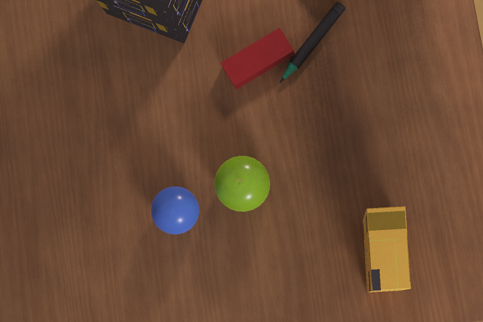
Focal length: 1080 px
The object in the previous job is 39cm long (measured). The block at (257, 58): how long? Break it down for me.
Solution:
Distance ≈ 131.1 cm
Opposite edges: (228, 76), (287, 41)
Size in the image = sqrt((287 - 228)^2 + (76 - 41)^2) = 69 px
Real size = distance * size in the image / focal length = 131.1 * 69 / 1080 = 8.4 cm
